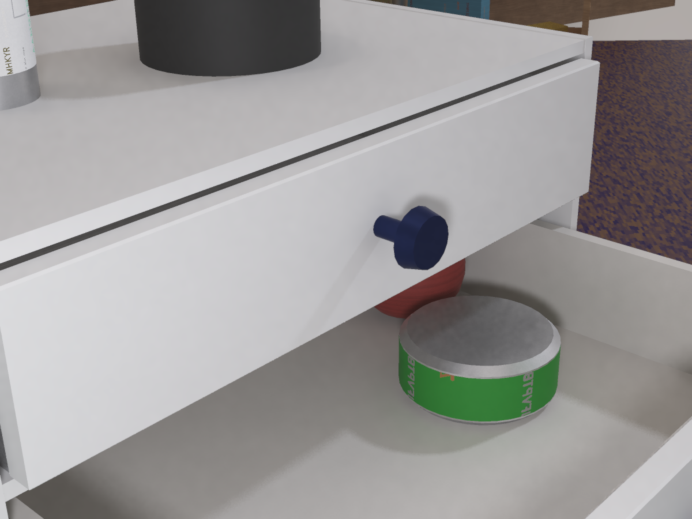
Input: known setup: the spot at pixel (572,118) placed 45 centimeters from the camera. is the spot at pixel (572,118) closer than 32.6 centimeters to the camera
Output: No
